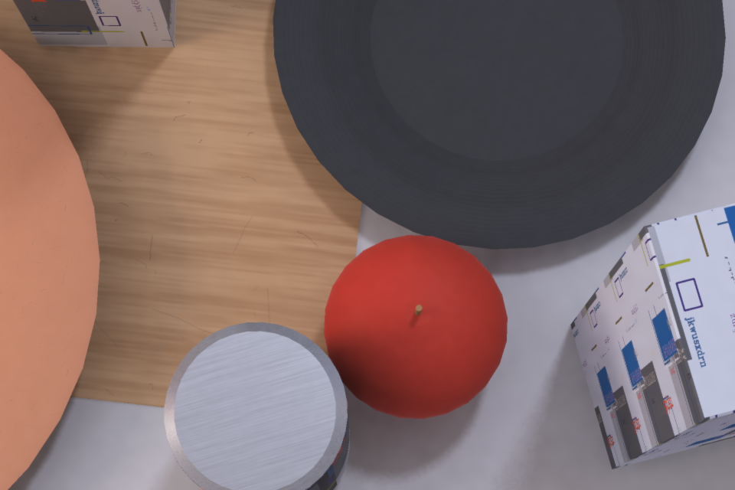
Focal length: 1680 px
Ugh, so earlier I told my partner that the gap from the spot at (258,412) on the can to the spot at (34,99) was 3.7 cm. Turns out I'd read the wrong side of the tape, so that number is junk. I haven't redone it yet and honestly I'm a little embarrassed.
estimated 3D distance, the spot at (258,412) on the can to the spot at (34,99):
20.6 cm
